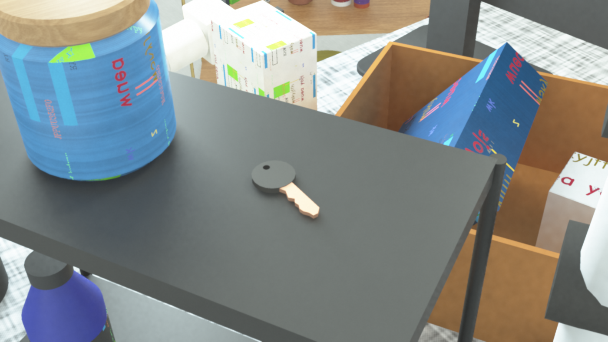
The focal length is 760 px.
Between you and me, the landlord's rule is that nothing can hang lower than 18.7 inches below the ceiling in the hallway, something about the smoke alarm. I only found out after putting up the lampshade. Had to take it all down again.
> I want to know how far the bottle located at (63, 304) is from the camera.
Approximately 20.3 inches.
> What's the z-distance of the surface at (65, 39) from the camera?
Approximately 14.1 inches.
